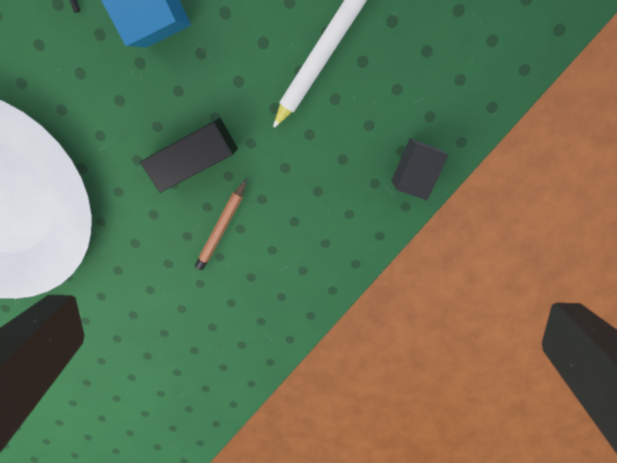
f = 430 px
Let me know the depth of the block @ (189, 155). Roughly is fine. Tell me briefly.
Estimated at 0.32 m.

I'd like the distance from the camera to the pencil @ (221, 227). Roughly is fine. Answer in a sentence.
The depth is 0.36 m.

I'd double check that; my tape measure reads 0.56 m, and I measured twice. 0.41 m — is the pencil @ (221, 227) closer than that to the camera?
No.

